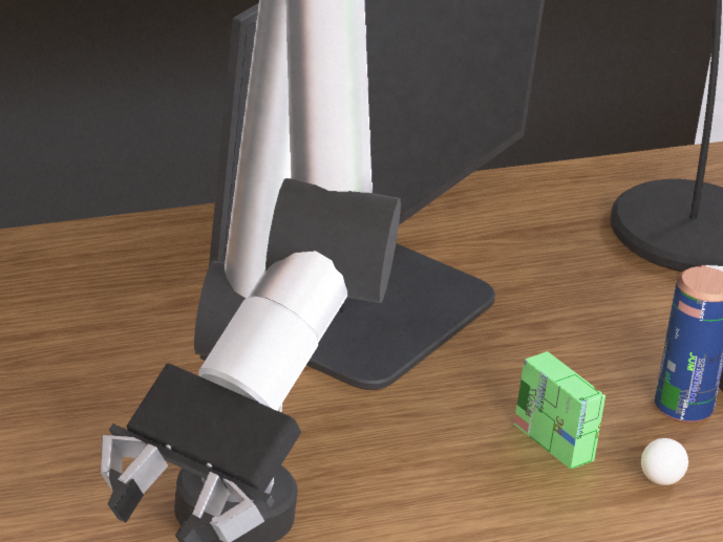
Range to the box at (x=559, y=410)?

Approximately 9.3 ft.

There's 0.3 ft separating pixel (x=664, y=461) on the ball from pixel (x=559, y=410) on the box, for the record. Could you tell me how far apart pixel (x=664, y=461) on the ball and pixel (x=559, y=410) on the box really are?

0.3 ft.

